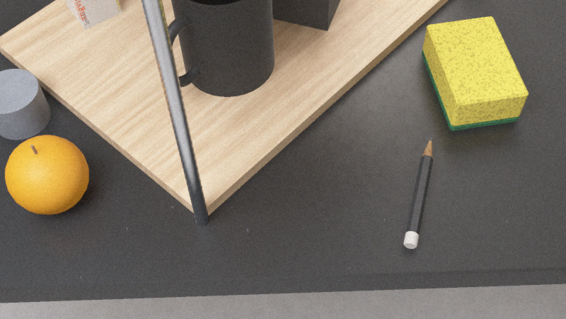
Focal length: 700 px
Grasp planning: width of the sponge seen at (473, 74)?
~72 mm
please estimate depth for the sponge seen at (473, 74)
~623 mm
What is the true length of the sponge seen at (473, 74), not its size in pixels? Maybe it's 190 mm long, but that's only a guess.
~105 mm
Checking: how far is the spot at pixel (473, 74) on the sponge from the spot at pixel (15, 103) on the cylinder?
~405 mm
